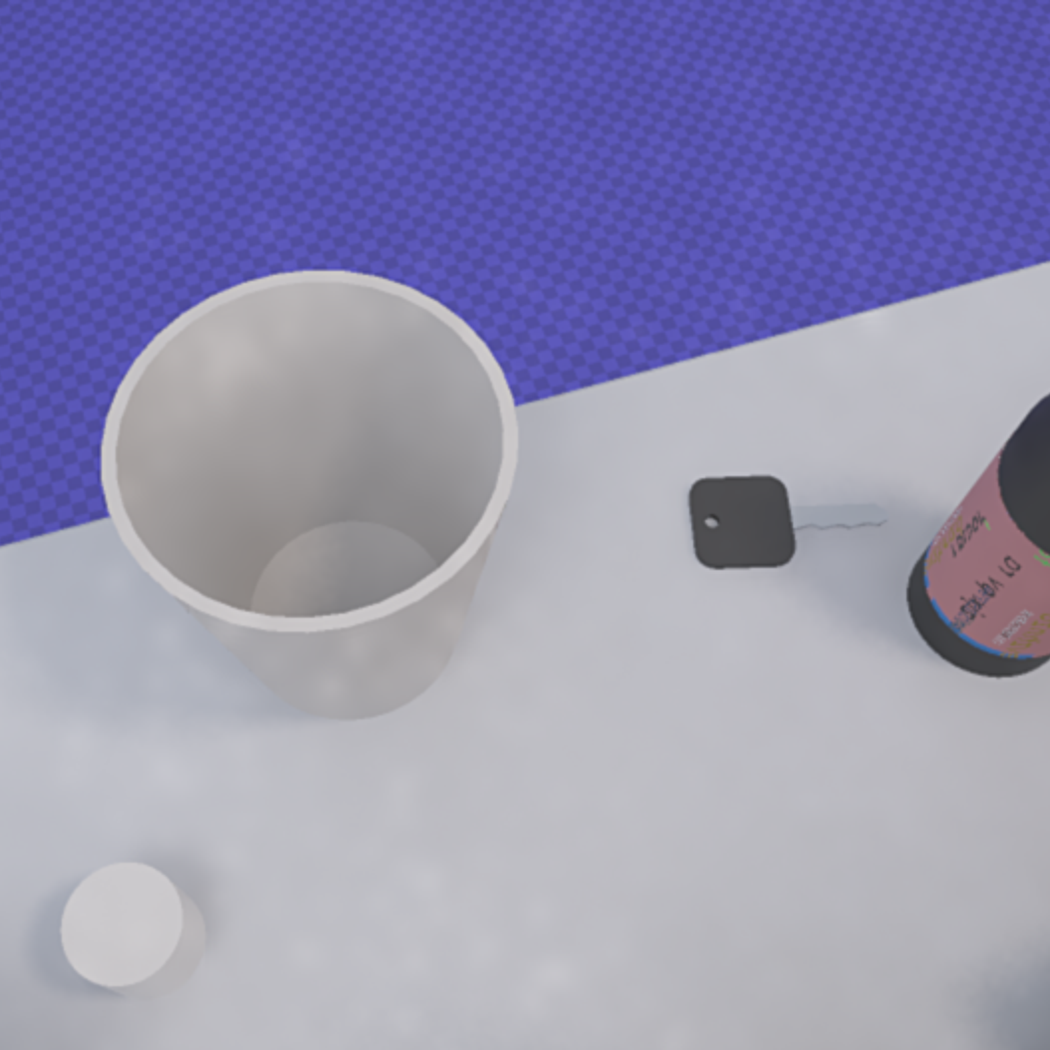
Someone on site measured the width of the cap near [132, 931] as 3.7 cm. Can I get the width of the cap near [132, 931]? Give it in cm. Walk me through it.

Real size = 3.7 cm, as given
So the width is 3.7 cm.
